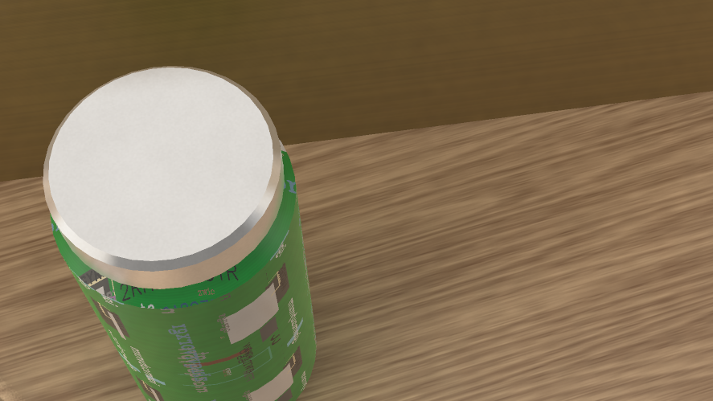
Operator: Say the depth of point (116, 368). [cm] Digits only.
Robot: 42
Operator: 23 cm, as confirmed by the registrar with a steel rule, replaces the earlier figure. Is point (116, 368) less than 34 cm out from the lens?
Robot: Yep.
